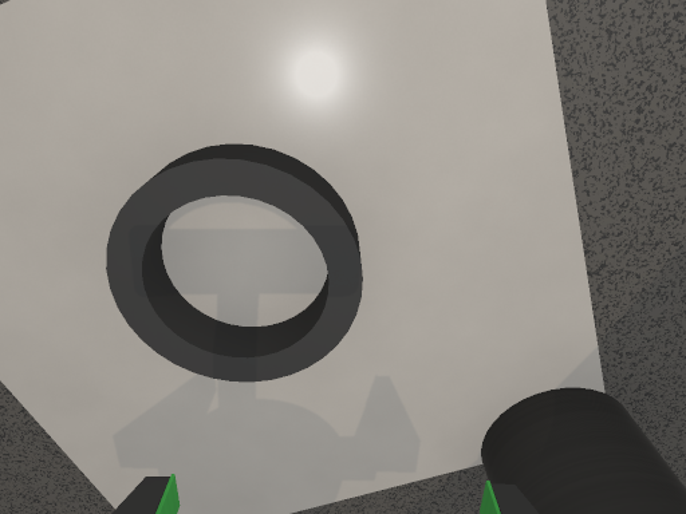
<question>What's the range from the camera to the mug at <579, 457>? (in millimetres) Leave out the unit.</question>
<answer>214</answer>
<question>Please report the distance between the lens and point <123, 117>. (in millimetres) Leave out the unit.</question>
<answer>186</answer>
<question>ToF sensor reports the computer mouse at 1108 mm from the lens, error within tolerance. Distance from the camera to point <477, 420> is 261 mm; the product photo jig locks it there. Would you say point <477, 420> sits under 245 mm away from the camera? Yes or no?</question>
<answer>No</answer>
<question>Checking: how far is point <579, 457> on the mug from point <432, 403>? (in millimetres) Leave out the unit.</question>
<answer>73</answer>
